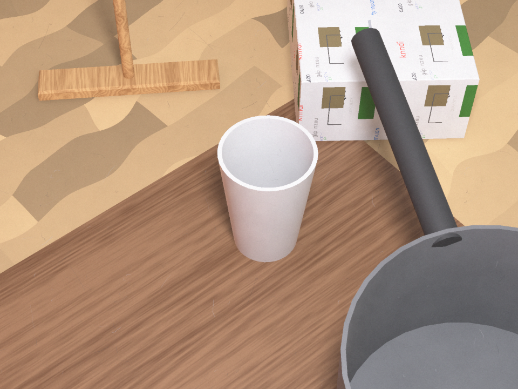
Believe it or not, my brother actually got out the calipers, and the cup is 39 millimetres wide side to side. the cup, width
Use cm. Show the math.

Actual size = 3.9 cm, as given
So the width is 3.9 cm.
